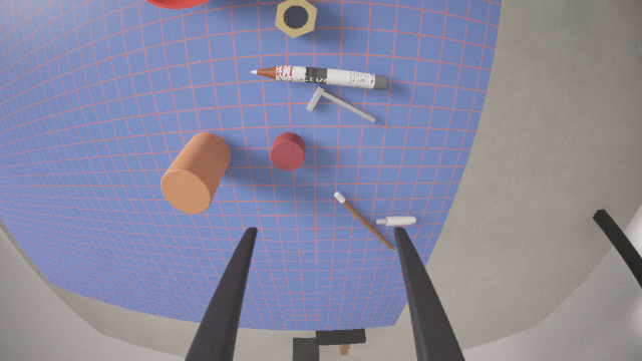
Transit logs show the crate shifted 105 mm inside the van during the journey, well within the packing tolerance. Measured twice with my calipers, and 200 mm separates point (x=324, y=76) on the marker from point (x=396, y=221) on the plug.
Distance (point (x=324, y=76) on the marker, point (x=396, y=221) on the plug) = 200 mm
